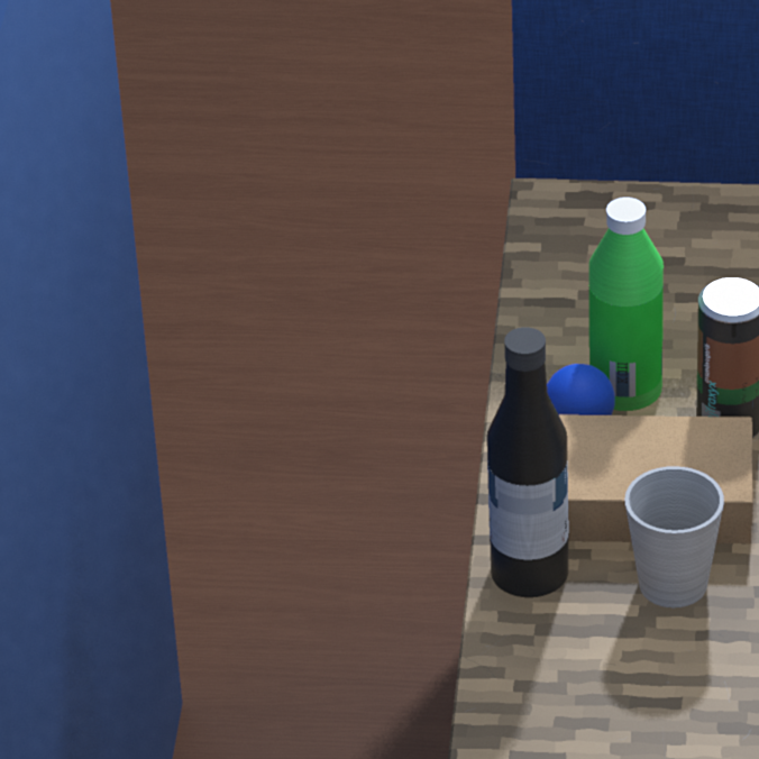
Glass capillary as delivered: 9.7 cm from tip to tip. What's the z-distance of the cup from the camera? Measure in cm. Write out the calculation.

Actual span: about 6.4 cm
Endpoints: (631, 536), (716, 536)
Span in pixels = 716 - 631 = 85 px
Focal length: about 3940 px
Distance from the camera = focal length * actual span / span in pixels = 3940 * 6.4 / 85 = 296.7 cm
